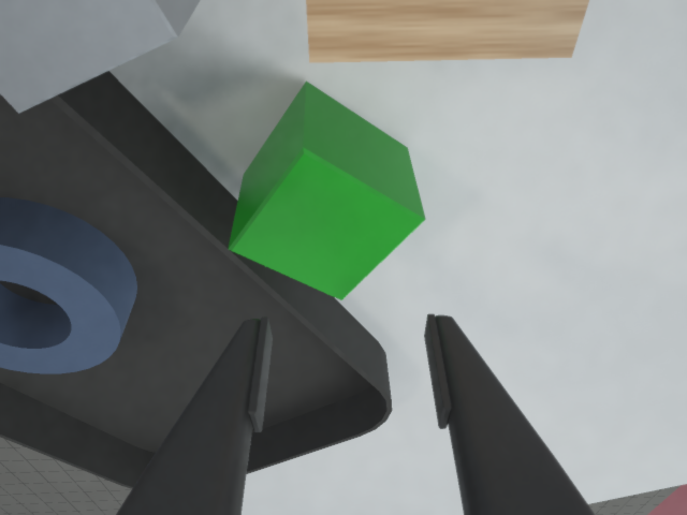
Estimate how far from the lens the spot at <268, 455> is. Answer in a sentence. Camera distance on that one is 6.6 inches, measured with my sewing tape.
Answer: The range from the camera to the spot at <268, 455> is 6.6 inches.
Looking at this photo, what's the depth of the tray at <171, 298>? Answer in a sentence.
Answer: The camera is separated from the tray at <171, 298> by 5 inches.
